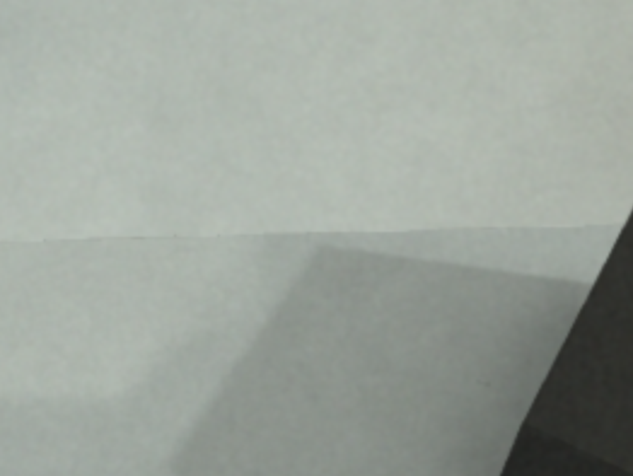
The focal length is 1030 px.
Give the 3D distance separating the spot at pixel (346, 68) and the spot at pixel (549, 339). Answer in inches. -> 52.8
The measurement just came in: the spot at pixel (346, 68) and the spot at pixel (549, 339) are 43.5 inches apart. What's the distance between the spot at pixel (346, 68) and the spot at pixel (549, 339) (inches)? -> 43.5
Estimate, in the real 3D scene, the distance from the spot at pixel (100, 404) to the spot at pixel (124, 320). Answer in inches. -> 0.7
